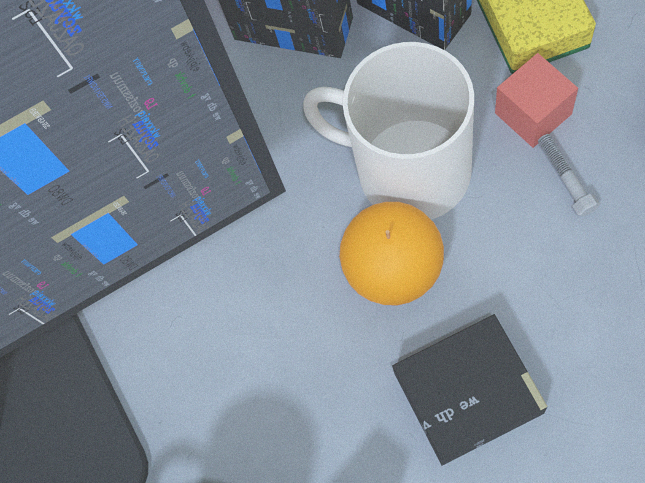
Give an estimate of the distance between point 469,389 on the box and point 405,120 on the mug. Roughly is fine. 22 cm.
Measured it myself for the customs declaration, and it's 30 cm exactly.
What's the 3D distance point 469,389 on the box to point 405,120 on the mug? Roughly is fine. 30 cm.
